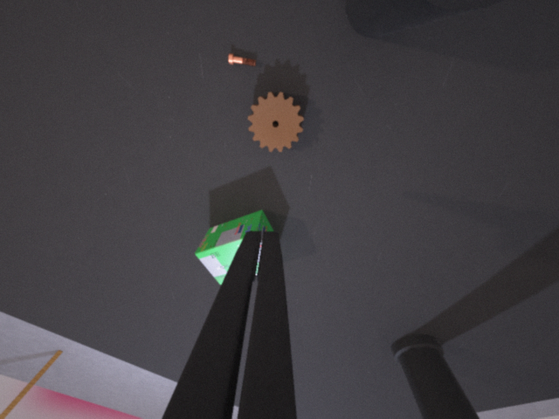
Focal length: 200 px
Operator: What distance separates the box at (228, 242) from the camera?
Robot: Looks like 8.7 inches.
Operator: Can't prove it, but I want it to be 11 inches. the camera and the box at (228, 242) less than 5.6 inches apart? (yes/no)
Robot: No
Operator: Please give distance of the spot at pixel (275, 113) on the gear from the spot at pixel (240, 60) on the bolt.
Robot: About 2.1 inches, straight-line.
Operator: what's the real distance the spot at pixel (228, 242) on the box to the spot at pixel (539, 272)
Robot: Straight line: 17.5 inches.
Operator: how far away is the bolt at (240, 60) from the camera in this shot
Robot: It's about 6.9 inches away.
